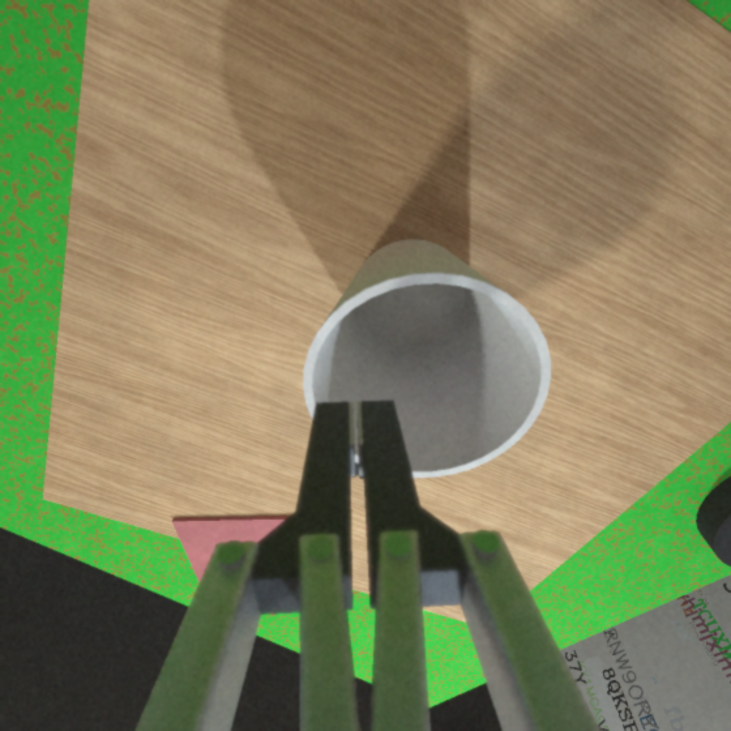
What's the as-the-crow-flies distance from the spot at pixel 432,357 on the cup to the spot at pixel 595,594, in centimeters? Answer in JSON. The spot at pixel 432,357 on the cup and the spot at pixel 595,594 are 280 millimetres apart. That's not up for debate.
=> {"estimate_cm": 28}
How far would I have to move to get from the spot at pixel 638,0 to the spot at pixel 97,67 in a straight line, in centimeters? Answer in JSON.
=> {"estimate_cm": 20.7}
